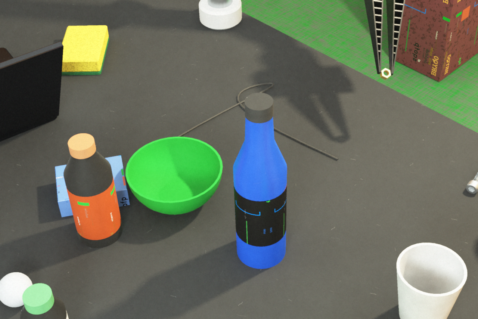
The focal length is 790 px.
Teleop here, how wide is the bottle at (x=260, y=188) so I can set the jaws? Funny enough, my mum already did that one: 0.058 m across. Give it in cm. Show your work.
Physical span ≈ 5.8 cm (given)
There's nothing to calculate: the width is 5.8 cm.
